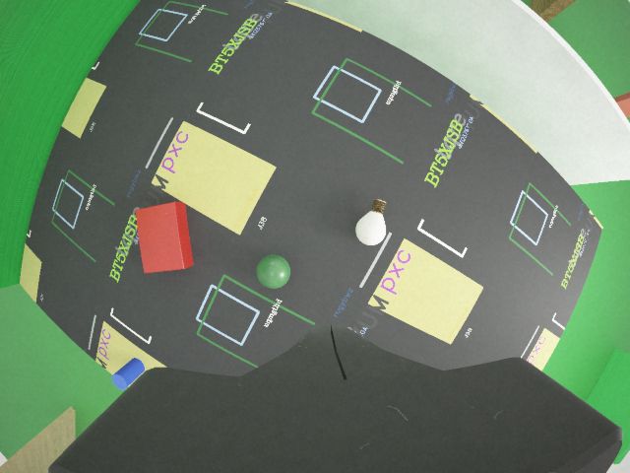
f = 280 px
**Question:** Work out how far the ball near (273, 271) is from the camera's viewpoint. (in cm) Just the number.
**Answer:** 32.7

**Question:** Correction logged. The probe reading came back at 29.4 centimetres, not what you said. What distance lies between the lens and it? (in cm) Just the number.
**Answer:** 29.4

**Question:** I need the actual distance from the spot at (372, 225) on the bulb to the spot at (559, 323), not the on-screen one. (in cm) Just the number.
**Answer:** 41.2

